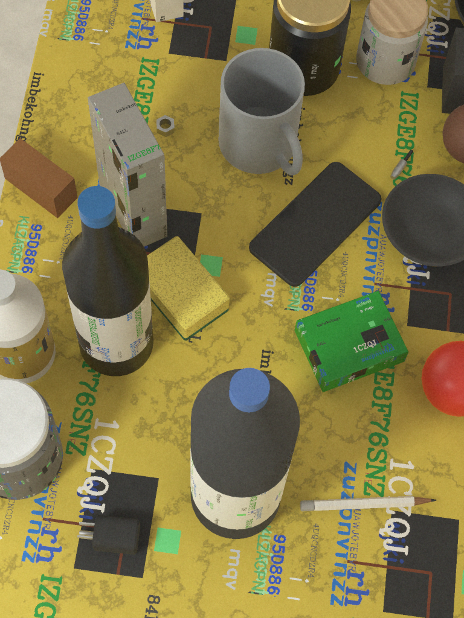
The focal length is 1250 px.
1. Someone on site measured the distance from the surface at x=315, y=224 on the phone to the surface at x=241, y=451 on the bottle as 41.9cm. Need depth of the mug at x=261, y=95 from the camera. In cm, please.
That's 137.7cm.
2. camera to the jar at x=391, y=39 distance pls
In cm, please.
The camera is 134cm from the jar at x=391, y=39.
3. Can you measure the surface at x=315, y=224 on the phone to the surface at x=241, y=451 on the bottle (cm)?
I'll go with the given 41.9cm.
